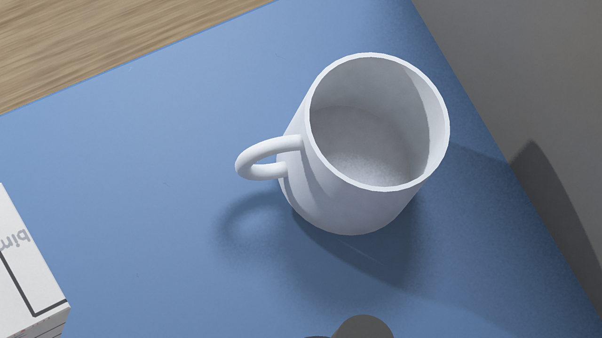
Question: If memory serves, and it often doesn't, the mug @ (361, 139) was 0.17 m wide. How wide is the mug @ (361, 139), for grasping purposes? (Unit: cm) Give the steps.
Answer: Depth ≈ 112.4 cm
Edge pixels: (294, 209), (426, 76)
Apparent size = √((426 − 294)² + (209 − 76)²) = 187 px
Focal length ≈ 1830 px
True size = depth × apparent size / focal length = 112.4 × 187 / 1830 = 11.5 cm
